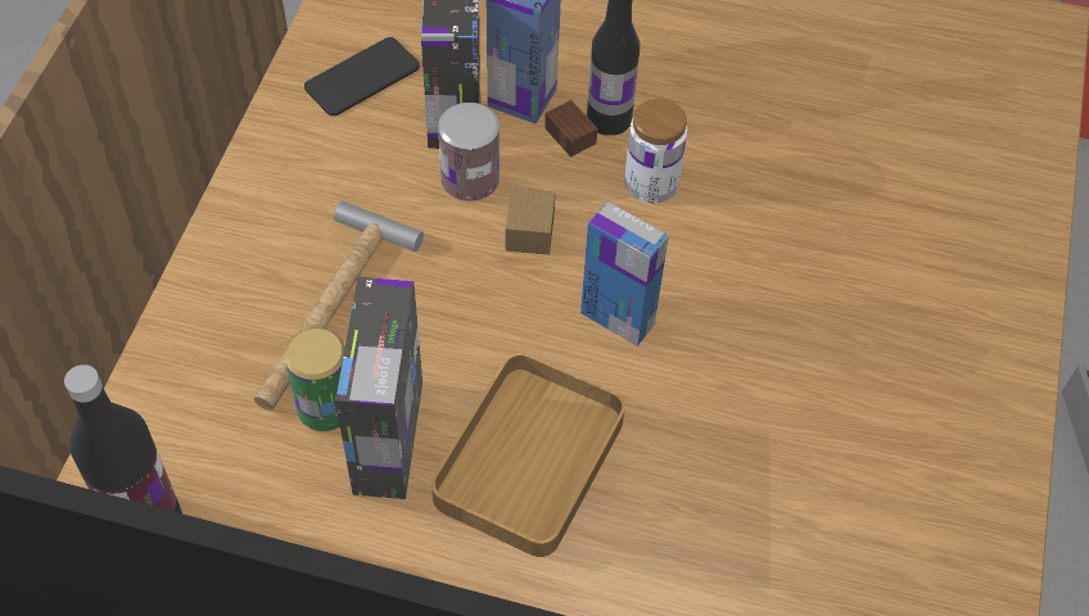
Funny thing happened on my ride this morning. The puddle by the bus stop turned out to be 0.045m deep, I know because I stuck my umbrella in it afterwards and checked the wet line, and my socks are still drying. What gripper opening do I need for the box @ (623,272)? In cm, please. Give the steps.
Depth ≈ 164.4 cm
Endpoints: (585, 268), (660, 279)
Size in the image = sqrt((660 - 585)^2 + (279 - 268)^2) = 76 px
Focal length ≈ 1460 px
Physical size = depth * size in the image / focal length = 164.4 * 76 / 1460 = 8.6 cm
